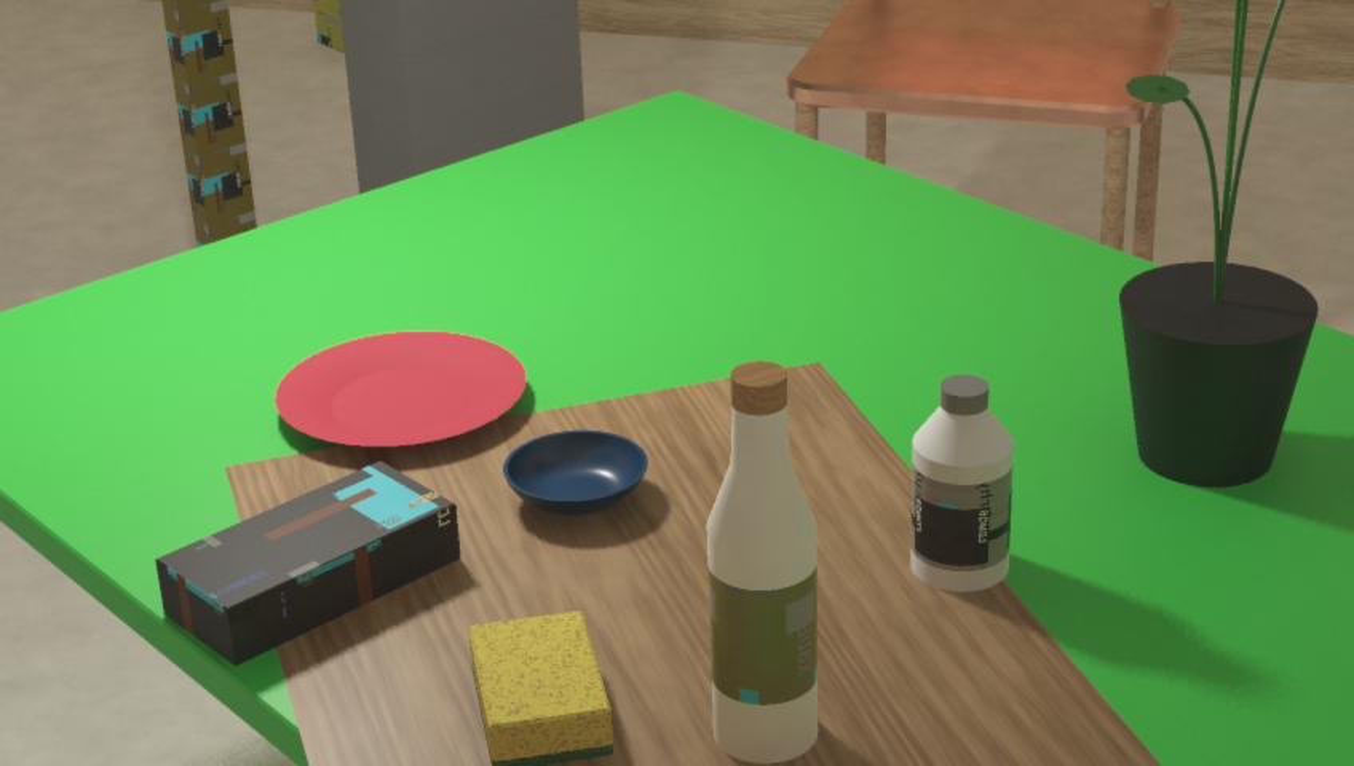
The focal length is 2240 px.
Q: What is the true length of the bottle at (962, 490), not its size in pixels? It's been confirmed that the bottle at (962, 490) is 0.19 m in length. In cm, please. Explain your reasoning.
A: True size ≈ 19.0 cm (given)
Answer: 19.0 cm
